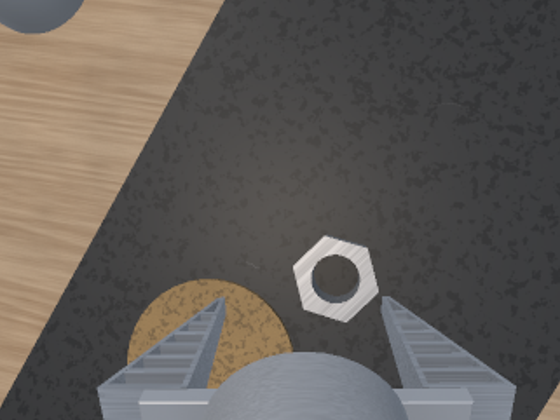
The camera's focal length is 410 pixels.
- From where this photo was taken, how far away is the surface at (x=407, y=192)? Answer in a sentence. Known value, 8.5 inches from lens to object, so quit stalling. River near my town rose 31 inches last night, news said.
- It's 8.5 inches.
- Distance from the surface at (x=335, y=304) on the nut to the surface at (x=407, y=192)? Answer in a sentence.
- I get 2.8 inches.
